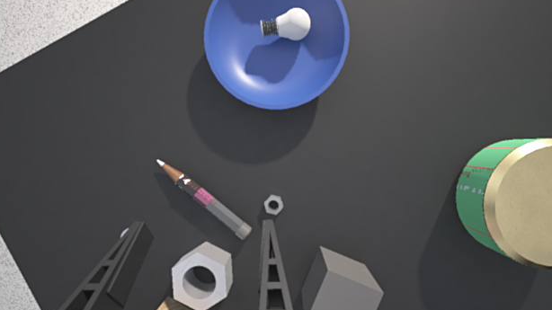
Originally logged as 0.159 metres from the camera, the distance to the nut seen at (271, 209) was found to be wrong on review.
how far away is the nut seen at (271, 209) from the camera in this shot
About 0.19 metres.
